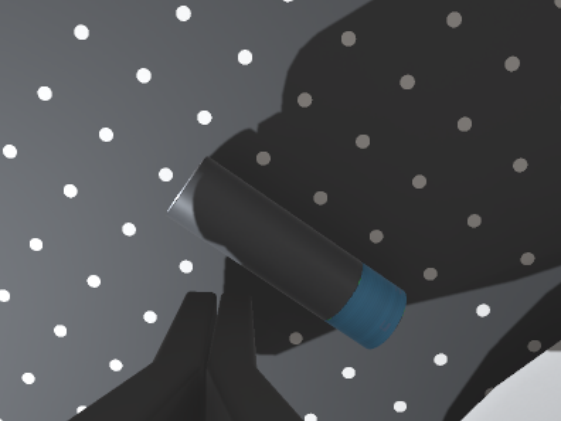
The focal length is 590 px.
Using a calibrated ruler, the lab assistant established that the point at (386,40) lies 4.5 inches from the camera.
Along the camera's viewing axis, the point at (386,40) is 4.5 inches out.
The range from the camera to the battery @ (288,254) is 4.4 inches.
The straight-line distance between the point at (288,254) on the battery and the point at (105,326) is 1.9 inches.
